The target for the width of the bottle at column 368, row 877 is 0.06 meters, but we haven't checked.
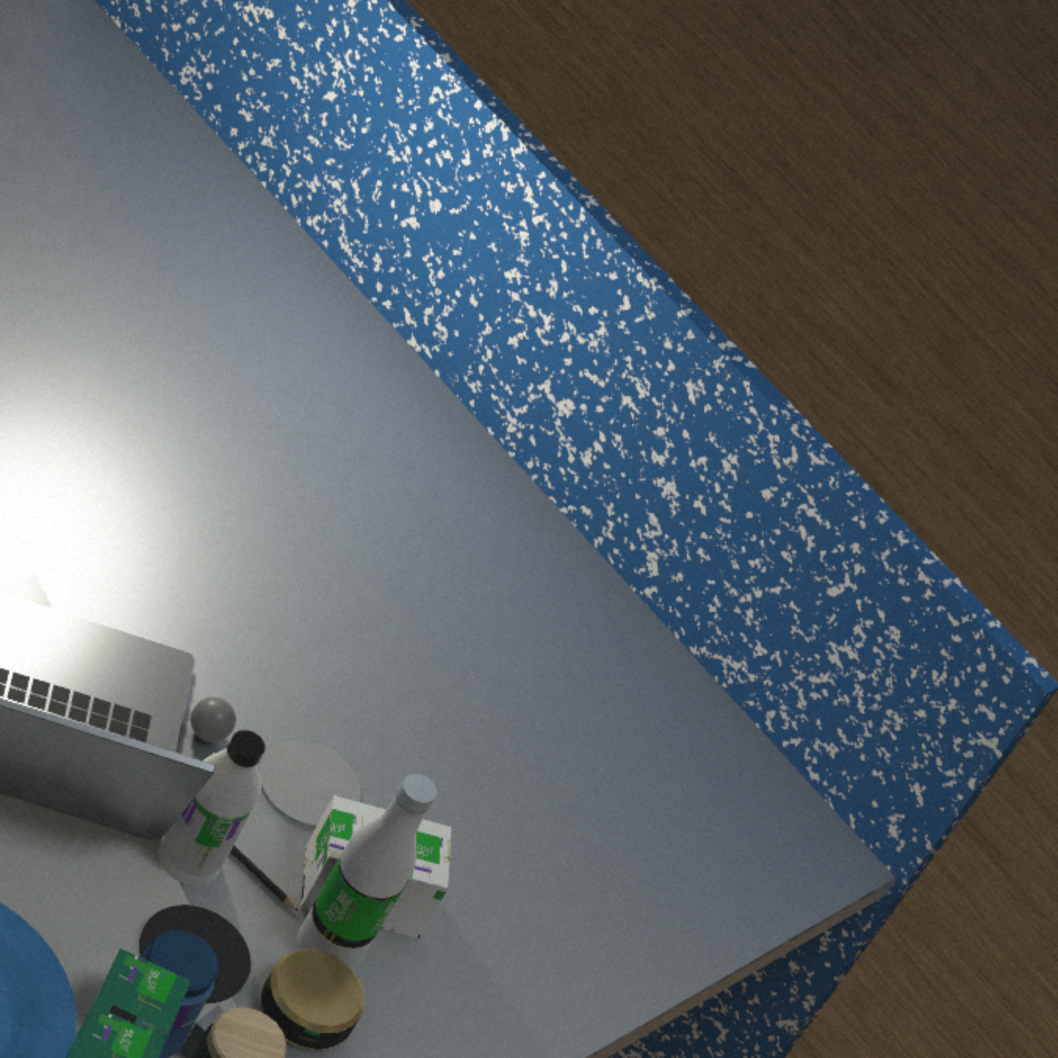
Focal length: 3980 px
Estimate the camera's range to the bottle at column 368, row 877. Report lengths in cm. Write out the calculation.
True span: about 5.8 cm
Edges: (342, 851), (402, 885)
Apparent span = sqrt((402 - 342)^2 + (885 - 851)^2) = 69 px
Distance from the camera = focal length * true span / apparent span = 3980 * 5.8 / 69 = 334.6 cm
